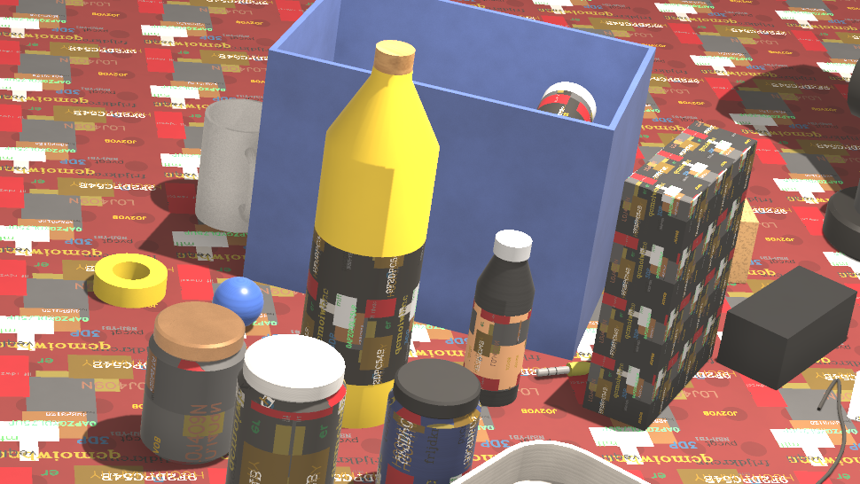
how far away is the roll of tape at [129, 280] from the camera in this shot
about 1.9 m
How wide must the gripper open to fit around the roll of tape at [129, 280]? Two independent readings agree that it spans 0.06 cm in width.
Roughly 0.06 m. The 0.06 cm figure must have the wrong number or unit.
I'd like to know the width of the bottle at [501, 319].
about 0.05 m
